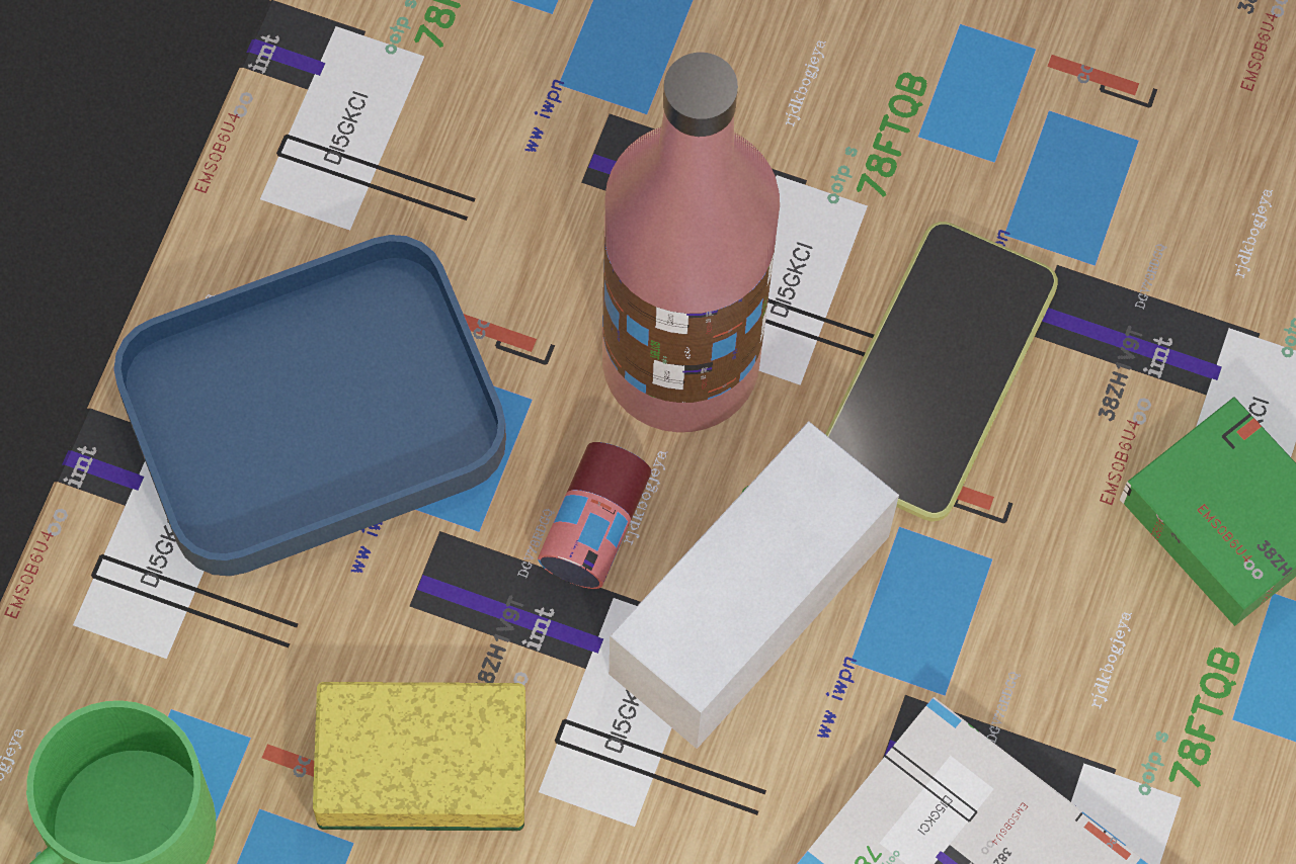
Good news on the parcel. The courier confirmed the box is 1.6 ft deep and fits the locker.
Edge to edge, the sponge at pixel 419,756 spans 0.2 ft.
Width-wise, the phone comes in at 0.2 ft.
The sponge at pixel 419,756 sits 5.5 ft from the camera.
